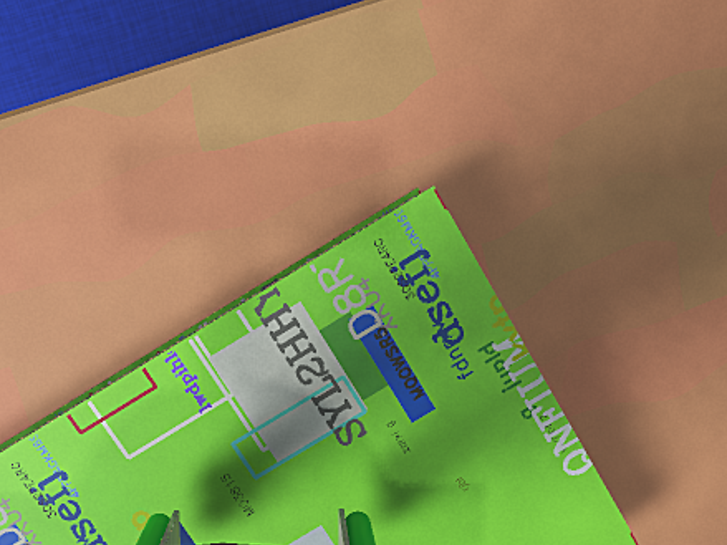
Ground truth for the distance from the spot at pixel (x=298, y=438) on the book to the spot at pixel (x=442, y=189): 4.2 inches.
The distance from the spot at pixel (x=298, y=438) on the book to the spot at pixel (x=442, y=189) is 4.2 inches.
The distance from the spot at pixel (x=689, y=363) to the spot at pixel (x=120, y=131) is 9.5 inches.
